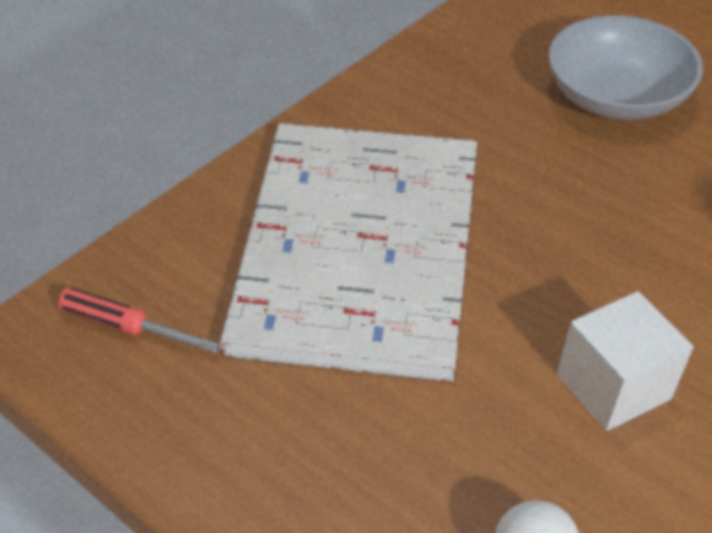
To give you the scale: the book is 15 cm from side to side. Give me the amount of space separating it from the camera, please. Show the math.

True span ≈ 15.0 cm (your figure)
Edges: (248, 237), (464, 261)
Apparent span = √((464 − 248)² + (261 − 237)²) = 217 px
Focal length ≈ 1070 px
Depth = focal length × true span ÷ apparent span = 1070 × 15.0 ÷ 217 = 74.0 cm
